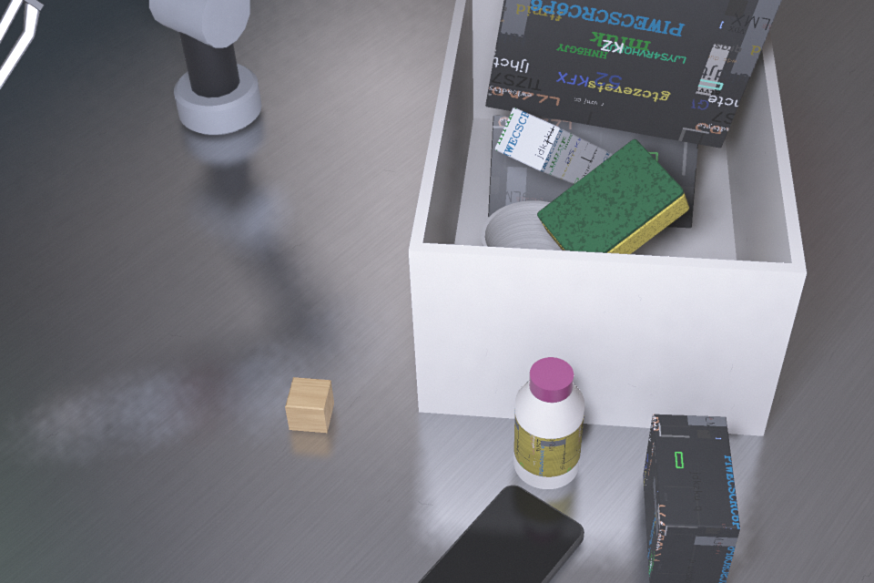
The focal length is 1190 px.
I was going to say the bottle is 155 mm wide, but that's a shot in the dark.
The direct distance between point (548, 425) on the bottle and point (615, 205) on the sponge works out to 179 mm.
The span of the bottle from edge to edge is 47 mm.
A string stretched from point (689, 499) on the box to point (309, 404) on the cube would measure 288 mm.
